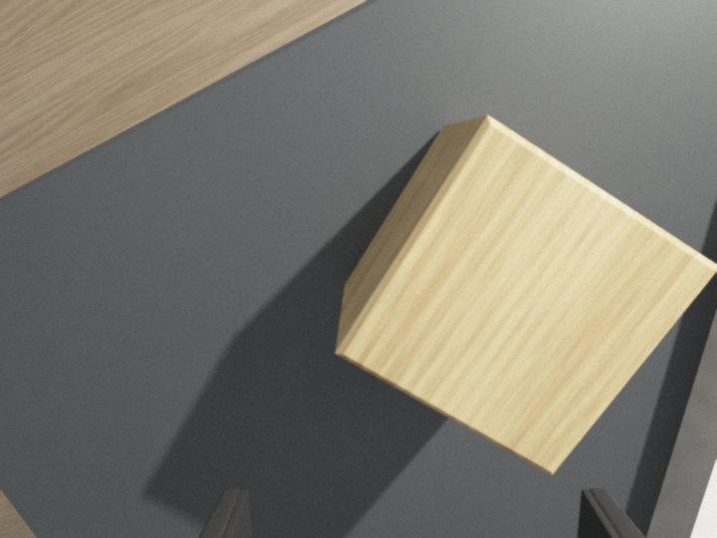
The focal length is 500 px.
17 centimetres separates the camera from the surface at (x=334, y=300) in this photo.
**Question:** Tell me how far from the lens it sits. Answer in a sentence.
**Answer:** It's 17 centimetres.

